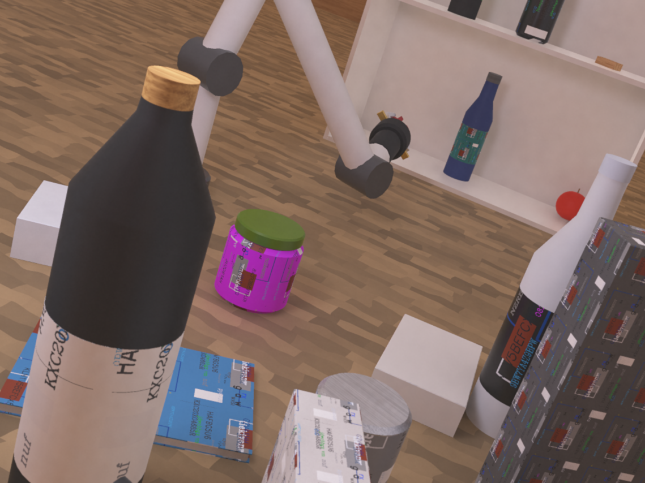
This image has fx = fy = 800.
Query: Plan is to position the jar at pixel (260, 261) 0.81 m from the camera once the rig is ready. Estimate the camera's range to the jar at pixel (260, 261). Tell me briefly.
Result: The depth of the jar at pixel (260, 261) is 0.864 m.
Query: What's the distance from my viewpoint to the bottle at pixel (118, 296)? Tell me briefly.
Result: Measured from the camera, the bottle at pixel (118, 296) is 0.454 m away.
